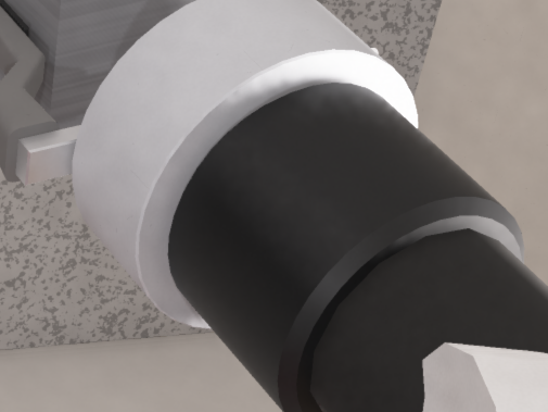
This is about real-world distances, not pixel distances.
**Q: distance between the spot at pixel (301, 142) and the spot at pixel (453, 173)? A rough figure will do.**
Roughly 3 centimetres.

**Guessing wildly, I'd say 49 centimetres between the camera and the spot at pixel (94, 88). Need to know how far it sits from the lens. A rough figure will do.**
Its depth is about 51 centimetres.

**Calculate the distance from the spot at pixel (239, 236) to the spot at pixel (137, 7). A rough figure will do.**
Roughly 10 centimetres.

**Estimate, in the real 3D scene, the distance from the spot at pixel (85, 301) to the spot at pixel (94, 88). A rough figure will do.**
214 centimetres or so.

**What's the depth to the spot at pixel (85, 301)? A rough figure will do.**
263 centimetres or so.

